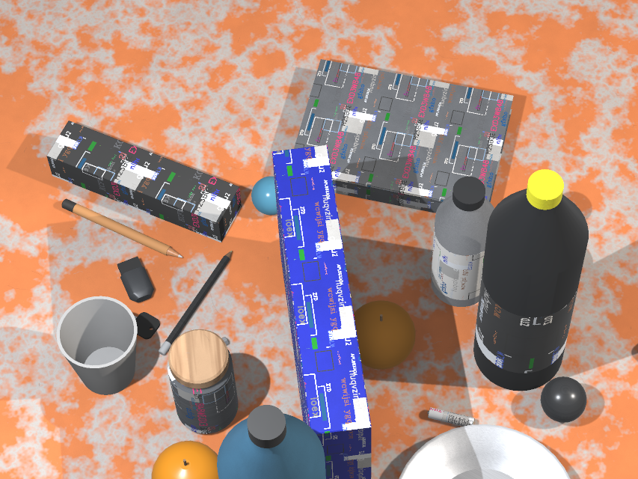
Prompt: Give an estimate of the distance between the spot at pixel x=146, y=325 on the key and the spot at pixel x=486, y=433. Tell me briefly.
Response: approx 1.2 feet

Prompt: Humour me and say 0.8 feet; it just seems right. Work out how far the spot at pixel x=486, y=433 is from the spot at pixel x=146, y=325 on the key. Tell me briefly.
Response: That's roughly 1.2 feet.

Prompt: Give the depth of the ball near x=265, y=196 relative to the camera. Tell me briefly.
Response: 6 feet from the camera.

